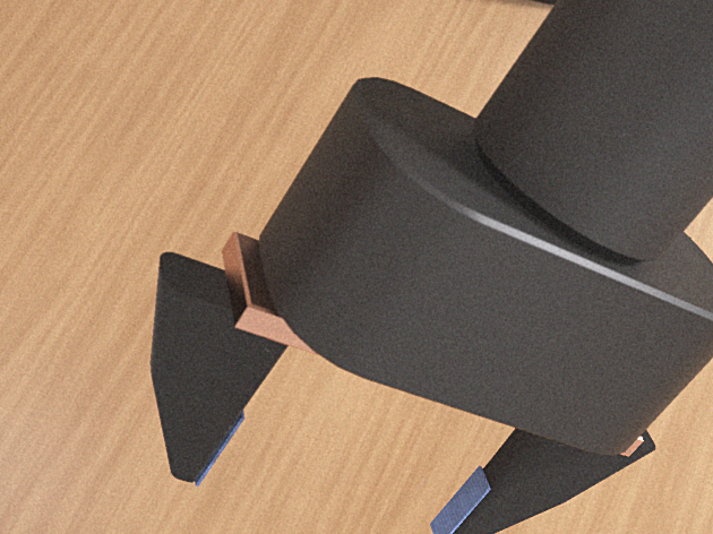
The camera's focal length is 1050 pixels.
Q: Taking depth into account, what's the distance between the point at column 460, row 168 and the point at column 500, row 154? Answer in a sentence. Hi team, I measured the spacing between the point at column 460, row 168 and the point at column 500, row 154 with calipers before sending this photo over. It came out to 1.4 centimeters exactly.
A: Measured in 3D, the distance from the point at column 460, row 168 to the point at column 500, row 154 is 1.4 centimeters.
